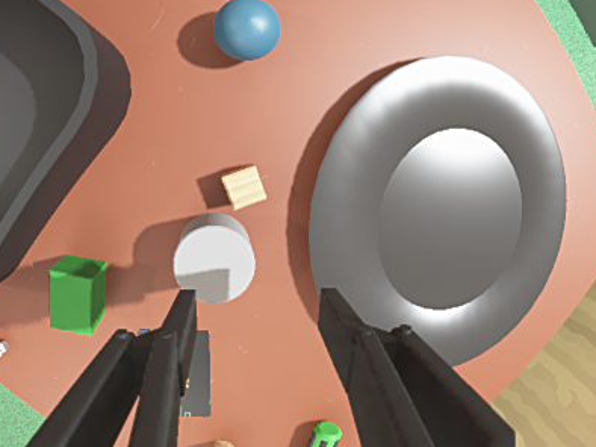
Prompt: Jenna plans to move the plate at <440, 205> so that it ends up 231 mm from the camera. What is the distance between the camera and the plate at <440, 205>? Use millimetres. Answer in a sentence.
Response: The plate at <440, 205> has a depth from the camera of 269 mm.

